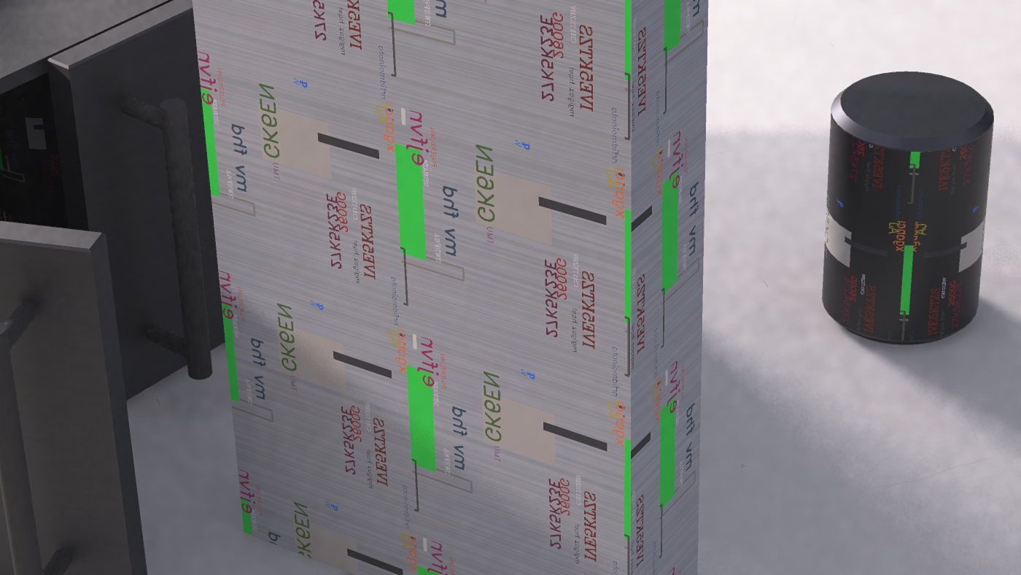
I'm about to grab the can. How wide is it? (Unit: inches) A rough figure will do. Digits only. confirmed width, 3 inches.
3
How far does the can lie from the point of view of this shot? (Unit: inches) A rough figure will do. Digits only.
47
